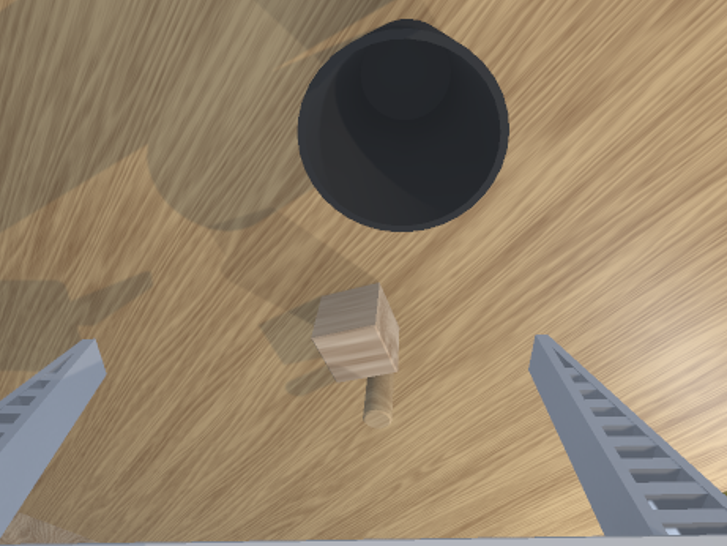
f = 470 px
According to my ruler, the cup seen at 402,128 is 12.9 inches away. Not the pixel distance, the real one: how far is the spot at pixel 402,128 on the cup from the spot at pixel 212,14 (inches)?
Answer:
5.9 inches
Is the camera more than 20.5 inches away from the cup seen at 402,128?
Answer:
No
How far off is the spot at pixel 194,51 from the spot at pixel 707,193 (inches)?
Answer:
15.4 inches
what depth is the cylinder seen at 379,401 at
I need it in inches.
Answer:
16.6 inches
